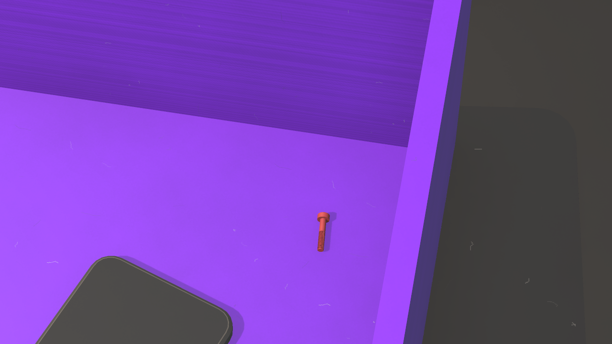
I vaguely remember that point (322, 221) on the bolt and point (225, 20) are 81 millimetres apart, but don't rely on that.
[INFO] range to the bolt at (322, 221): 922 millimetres
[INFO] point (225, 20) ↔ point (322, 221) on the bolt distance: 105 millimetres
